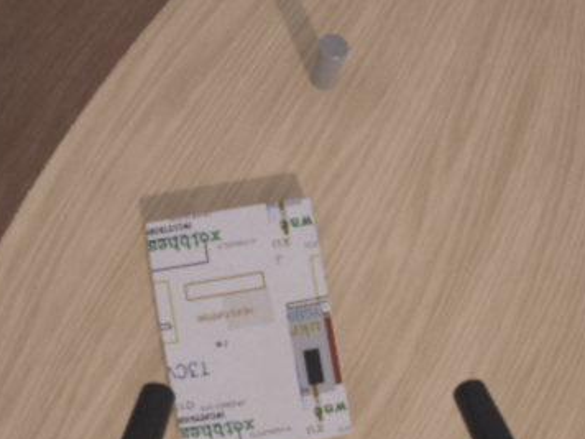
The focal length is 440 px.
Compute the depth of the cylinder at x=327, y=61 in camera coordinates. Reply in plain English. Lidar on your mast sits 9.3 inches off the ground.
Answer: About 12.4 inches from the camera.
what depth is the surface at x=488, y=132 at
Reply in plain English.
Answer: It's roughly 14.6 inches from the lens.
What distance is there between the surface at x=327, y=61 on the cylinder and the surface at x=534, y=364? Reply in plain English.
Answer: Roughly 12.1 inches.
